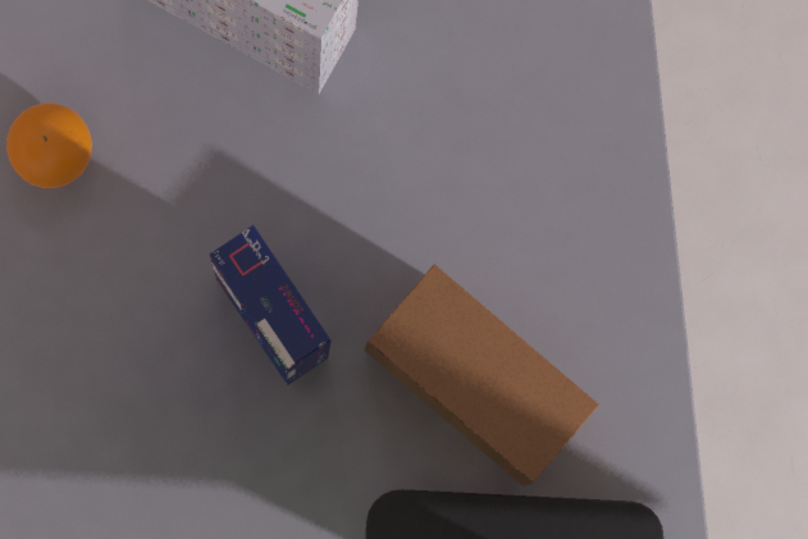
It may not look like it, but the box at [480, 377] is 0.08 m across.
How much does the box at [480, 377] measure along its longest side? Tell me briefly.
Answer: 0.16 m end to end.
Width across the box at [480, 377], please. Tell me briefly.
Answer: 0.08 m
